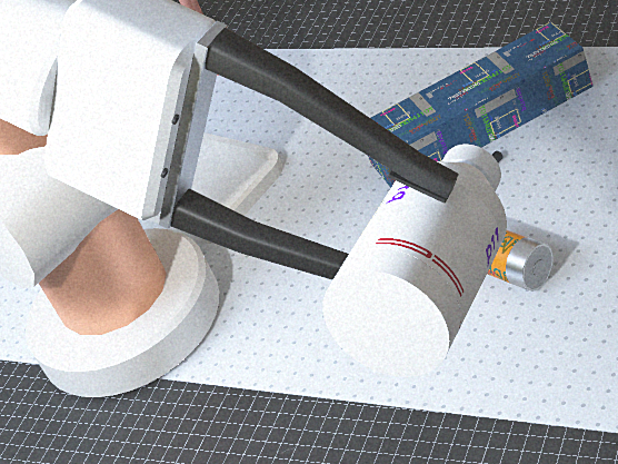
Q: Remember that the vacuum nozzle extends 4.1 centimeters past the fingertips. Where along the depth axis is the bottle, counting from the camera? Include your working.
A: Actual size ≈ 5.6 cm
Edges: (366, 228), (480, 285)
Apparent size = √((480 − 366)² + (285 − 228)²) = 127 px
Focal length ≈ 1410 px
Depth = focal length × actual size ÷ apparent size = 1410 × 5.6 ÷ 127 = 62.2 cm
